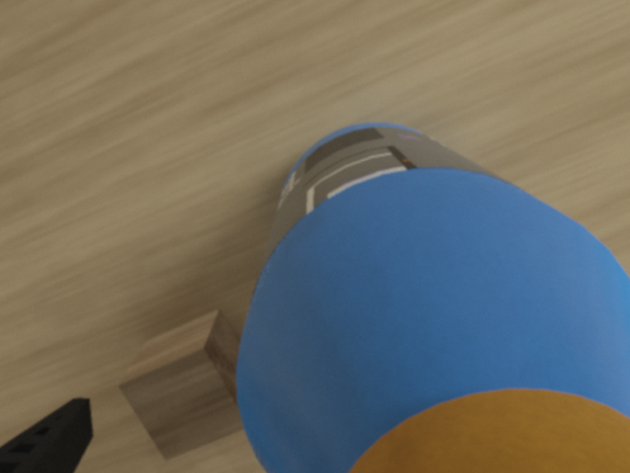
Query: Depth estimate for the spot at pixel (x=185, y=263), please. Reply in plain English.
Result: The camera is 16 cm from the spot at pixel (x=185, y=263).
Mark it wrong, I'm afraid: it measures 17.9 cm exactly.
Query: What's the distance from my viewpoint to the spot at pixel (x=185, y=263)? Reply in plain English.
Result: According to the information above, 17.9 cm.
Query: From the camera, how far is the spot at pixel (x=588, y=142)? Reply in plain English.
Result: It's 16.9 cm away.
